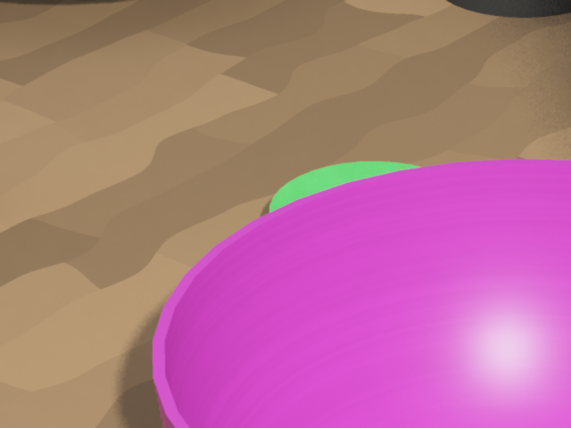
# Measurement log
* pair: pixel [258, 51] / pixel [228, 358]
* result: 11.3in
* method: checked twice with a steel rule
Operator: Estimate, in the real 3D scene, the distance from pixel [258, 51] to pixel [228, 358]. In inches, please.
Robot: It comes to 11.3in.
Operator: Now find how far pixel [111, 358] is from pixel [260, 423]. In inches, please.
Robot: I get 3.9in.
